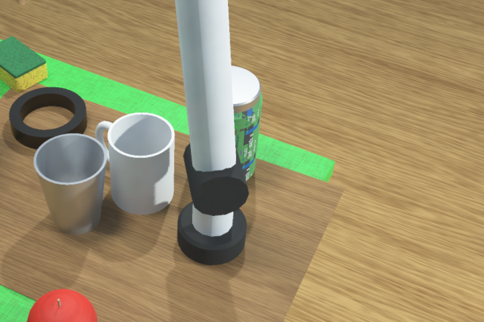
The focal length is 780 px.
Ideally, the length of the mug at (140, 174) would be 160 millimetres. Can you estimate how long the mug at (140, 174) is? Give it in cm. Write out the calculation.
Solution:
Distance ≈ 95.6 cm
Edge pixels: (129, 114), (155, 211)
Size in pixels = sqrt((155 - 129)^2 + (211 - 114)^2) = 100 px
Physical size = distance * size in pixels / focal length = 95.6 * 100 / 780 = 12.3 cm
